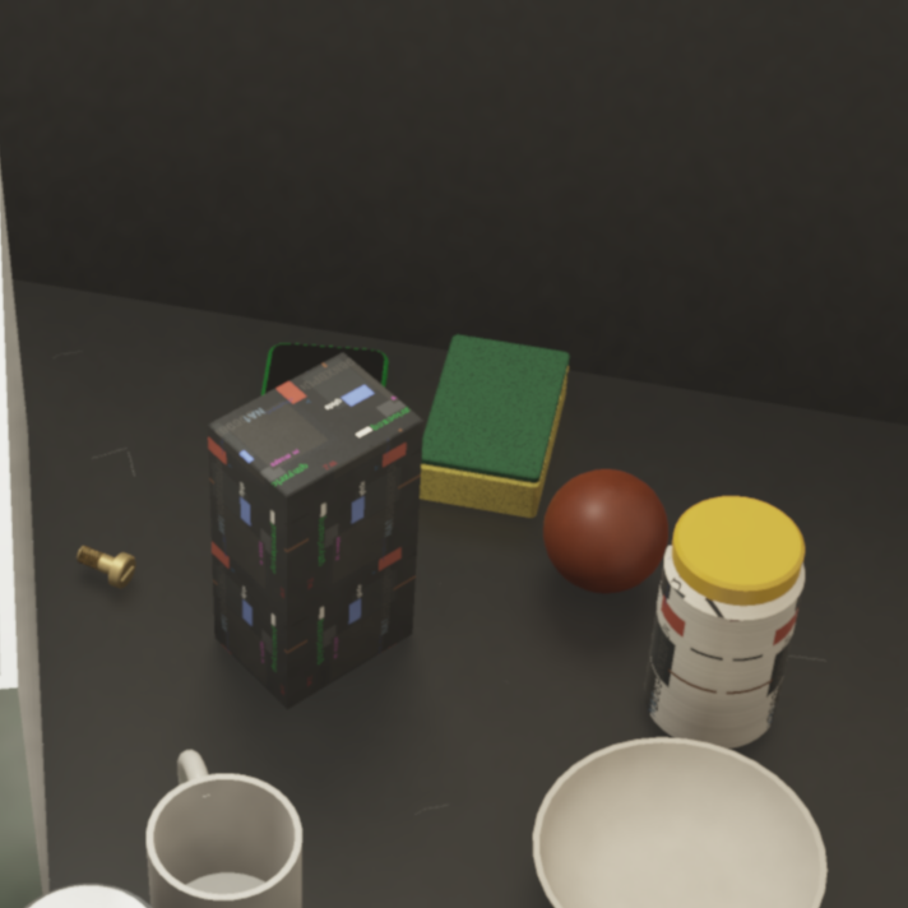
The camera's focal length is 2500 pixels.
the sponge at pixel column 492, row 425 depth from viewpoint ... 1.4m
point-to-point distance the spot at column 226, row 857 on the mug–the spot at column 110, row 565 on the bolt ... 0.21m
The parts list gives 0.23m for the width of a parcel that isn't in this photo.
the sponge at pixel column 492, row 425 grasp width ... 0.07m
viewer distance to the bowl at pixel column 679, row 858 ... 1.23m
